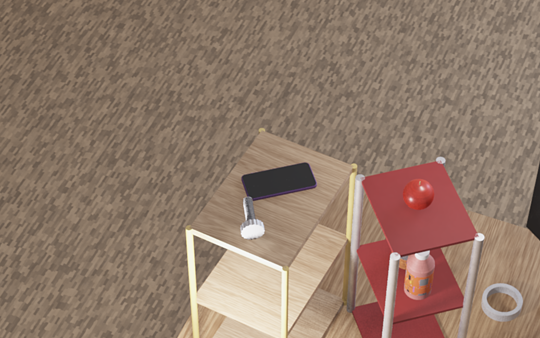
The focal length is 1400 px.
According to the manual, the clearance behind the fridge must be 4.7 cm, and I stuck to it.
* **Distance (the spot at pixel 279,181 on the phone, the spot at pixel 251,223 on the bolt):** 16 cm.
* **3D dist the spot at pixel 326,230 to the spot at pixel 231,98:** 186 cm.
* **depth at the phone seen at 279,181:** 295 cm.
